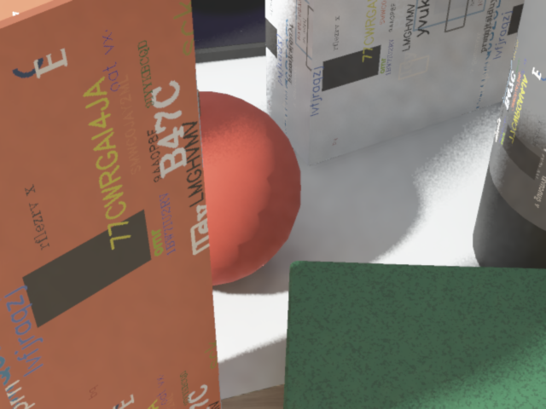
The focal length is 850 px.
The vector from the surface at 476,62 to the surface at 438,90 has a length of 2.1 cm.
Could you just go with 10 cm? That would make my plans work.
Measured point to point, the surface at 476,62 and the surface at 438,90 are 2.1 cm apart.
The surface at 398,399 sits 24.2 cm from the camera.
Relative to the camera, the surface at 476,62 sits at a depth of 38.3 cm.
